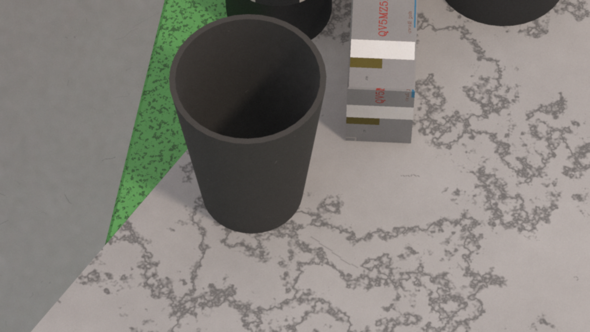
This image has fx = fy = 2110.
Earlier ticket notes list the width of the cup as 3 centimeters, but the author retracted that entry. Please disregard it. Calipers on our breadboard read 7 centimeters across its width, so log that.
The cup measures 7 centimeters across.
